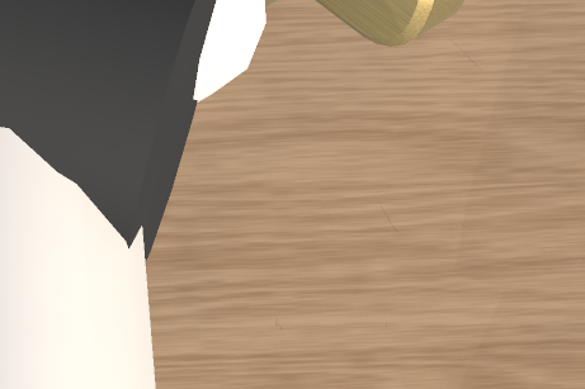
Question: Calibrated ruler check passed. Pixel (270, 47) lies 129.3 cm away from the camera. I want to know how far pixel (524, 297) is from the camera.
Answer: It's 127.2 cm away.

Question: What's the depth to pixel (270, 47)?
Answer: Using the given value, 129.3 cm.

